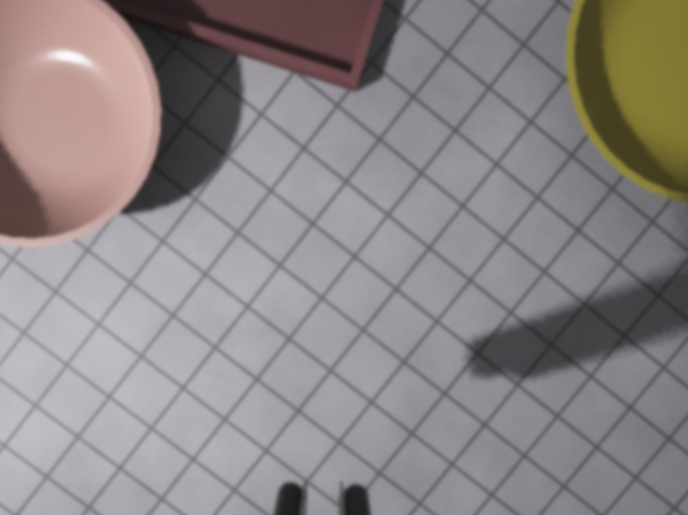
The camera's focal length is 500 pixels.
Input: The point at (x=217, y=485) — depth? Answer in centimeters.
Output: 22 cm
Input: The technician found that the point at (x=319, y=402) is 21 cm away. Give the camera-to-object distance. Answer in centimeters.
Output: 21 cm
